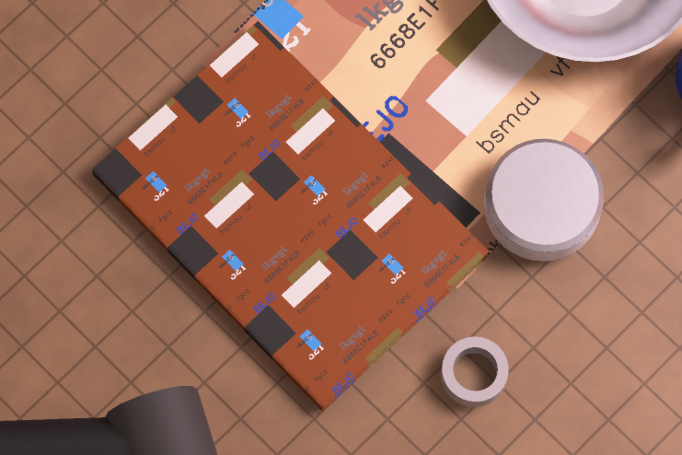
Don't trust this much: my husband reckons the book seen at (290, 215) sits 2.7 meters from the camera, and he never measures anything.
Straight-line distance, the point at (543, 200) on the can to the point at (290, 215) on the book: 0.2 meters.
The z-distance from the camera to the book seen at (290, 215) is 2 meters.
